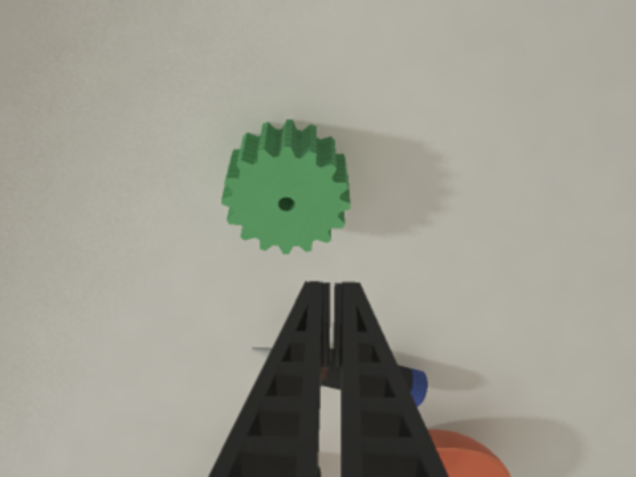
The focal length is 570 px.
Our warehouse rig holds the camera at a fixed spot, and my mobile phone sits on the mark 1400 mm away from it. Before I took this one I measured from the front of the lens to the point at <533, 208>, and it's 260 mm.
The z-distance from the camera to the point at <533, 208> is 260 mm.
